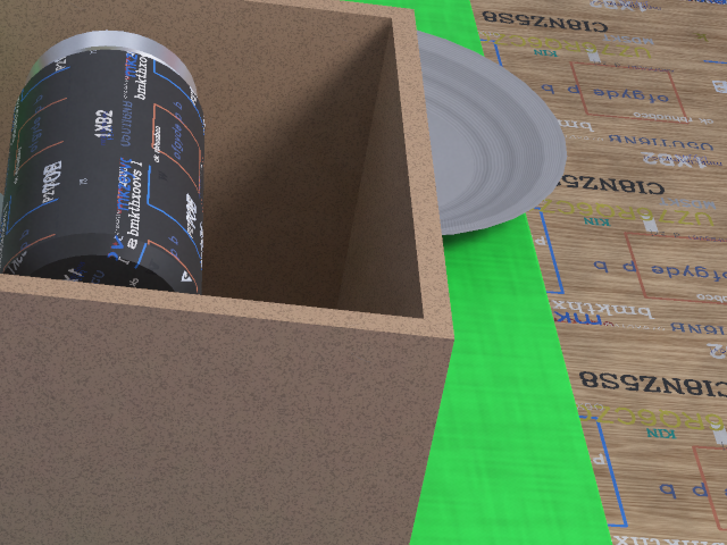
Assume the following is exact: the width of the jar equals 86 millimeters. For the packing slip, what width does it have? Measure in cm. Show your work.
Physical span ≈ 8.6 cm, as given
There's nothing to calculate: the width is 8.6 cm.
